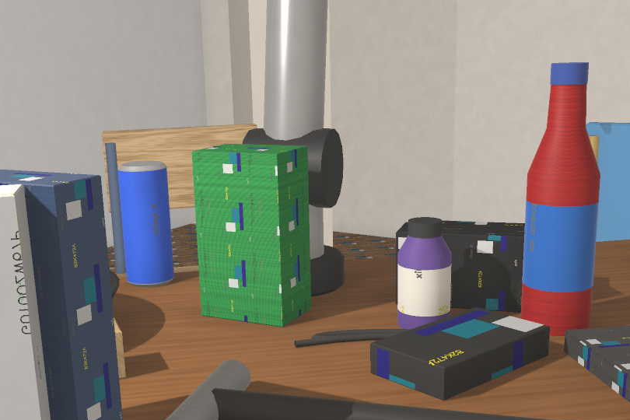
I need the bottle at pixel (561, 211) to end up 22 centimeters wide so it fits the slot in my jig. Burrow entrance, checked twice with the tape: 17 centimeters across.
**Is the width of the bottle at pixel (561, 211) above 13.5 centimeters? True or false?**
False

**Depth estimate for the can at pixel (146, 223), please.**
91.6 centimeters

